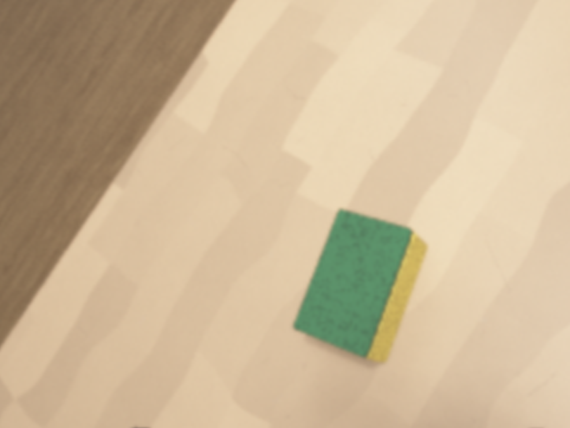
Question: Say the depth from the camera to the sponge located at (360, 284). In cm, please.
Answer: 38.4

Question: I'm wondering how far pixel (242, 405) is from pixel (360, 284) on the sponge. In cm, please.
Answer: 13.6

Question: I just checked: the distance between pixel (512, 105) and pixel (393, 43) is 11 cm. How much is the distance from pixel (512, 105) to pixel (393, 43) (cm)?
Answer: 11

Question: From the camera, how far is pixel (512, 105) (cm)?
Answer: 40

